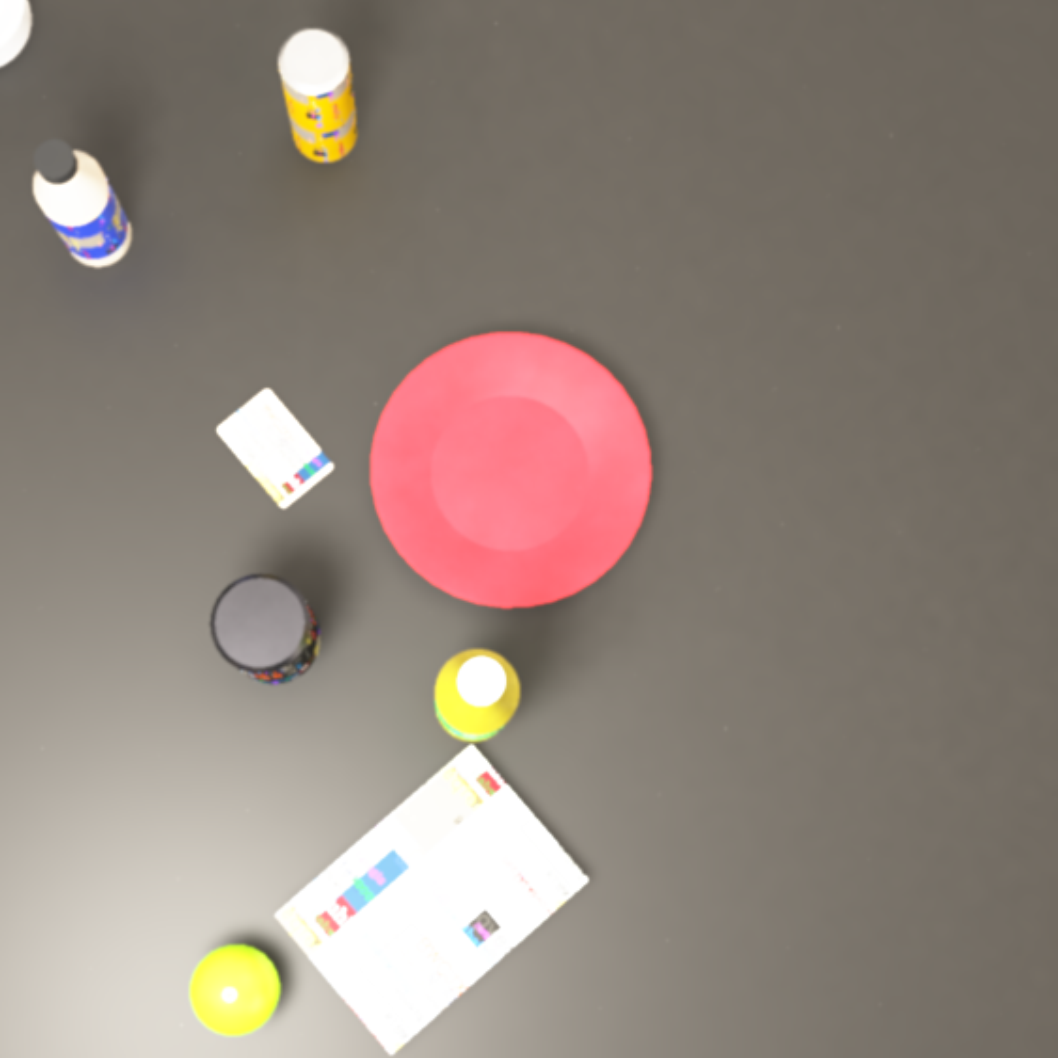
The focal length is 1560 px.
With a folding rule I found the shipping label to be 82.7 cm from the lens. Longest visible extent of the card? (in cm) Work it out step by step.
Distance from the camera ≈ 127.6 cm
Opposite edges: (241, 408), (308, 487)
Size in the image = √((308 - 241)² + (487 - 408)²) = 104 px
Physical size = distance from the camera · size in the image / focal length = 127.6 · 104 / 1560 = 8.5 cm
